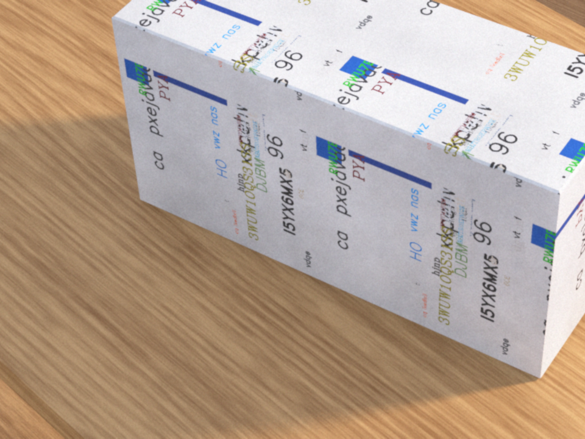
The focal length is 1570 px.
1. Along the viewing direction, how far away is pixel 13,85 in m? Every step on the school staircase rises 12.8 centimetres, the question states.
Approximately 0.682 metres.
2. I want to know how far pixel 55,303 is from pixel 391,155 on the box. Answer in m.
Approximately 0.149 metres.
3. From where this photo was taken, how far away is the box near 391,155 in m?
Approximately 0.523 metres.
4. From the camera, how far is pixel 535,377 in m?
Approximately 0.555 metres.
